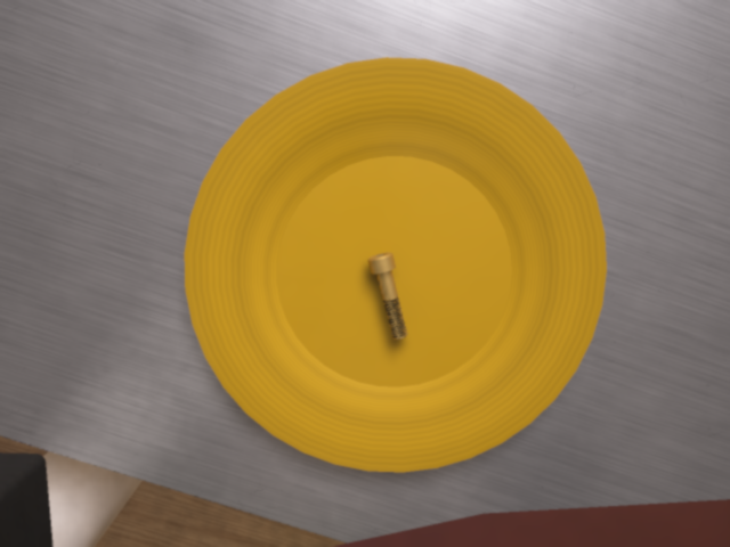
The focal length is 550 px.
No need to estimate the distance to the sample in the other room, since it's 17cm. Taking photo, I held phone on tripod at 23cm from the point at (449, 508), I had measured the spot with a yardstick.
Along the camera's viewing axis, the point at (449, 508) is 23cm out.
